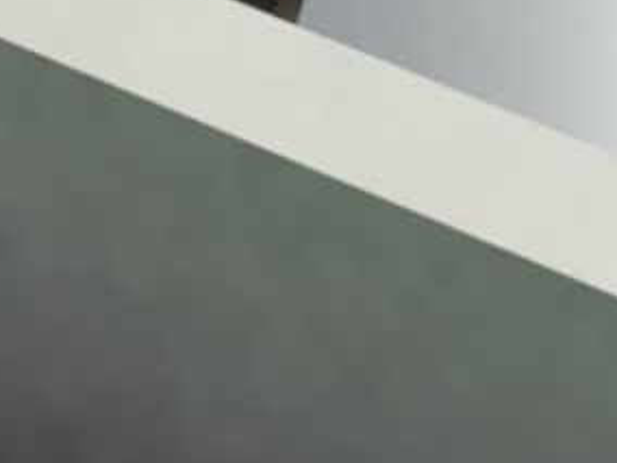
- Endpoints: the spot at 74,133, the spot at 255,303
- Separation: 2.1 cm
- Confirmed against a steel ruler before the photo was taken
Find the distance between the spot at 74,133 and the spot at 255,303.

2.1 cm

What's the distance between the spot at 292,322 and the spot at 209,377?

approximately 1.9 cm

